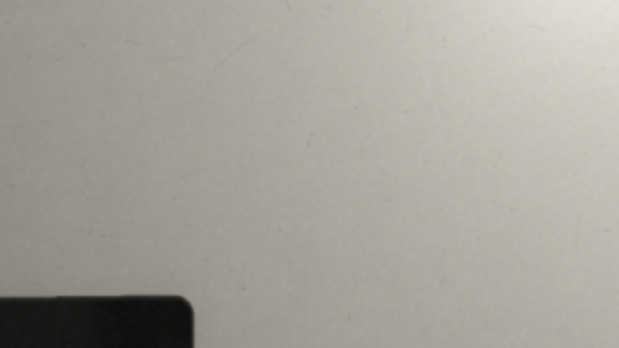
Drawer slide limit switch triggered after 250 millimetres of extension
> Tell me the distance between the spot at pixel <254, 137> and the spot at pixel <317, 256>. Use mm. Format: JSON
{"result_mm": 73}
